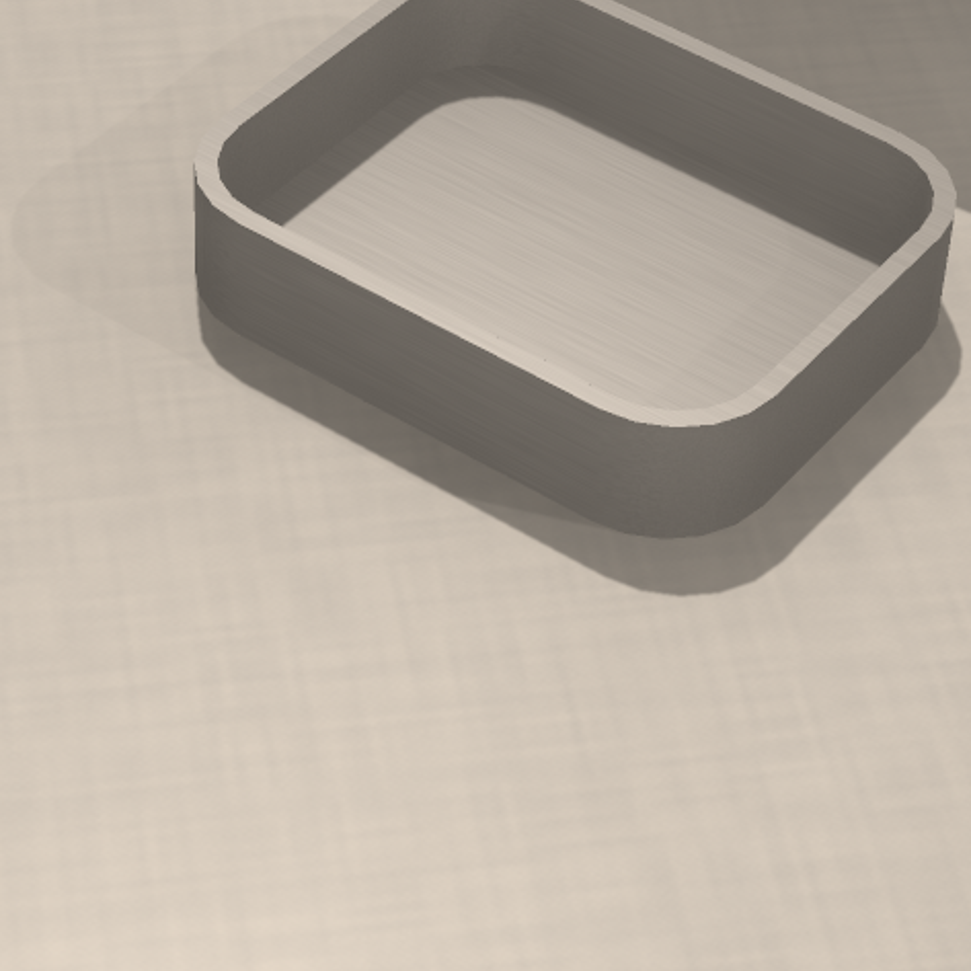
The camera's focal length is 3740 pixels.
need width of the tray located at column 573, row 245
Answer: 9.7 centimetres.
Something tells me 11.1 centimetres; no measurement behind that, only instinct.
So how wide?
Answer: 9.7 centimetres.
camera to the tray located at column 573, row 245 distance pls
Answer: 53.6 centimetres.
